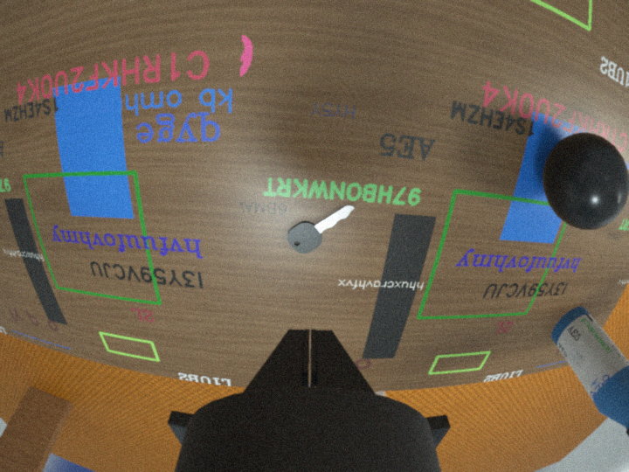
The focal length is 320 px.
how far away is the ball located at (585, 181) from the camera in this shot roughly 15.1 centimeters
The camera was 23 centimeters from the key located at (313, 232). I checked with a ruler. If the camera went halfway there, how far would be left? 11.5 centimeters
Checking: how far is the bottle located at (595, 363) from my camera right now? roughly 22.4 centimeters
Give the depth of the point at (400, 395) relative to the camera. roughly 175.2 centimeters
